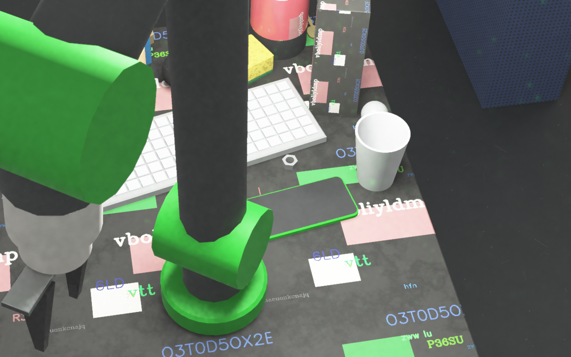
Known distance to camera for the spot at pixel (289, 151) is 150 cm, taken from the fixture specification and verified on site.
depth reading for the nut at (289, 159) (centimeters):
149.2
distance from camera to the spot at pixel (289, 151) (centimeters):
150
